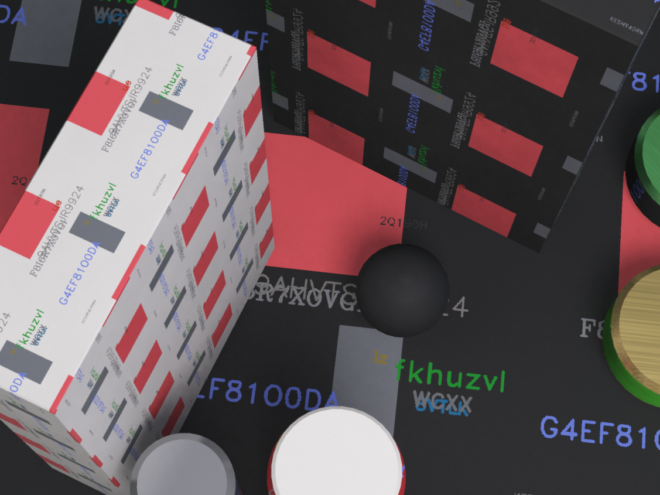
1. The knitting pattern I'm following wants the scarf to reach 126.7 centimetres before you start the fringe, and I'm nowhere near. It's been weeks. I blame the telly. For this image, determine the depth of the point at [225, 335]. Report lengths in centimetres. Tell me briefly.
The camera is separated from the point at [225, 335] by 82.9 centimetres.
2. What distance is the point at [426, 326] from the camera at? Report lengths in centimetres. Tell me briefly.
The z-distance from the camera to the point at [426, 326] is 81 centimetres.
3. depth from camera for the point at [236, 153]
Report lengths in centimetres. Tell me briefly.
The distance between the lens and the point at [236, 153] is 65.2 centimetres.
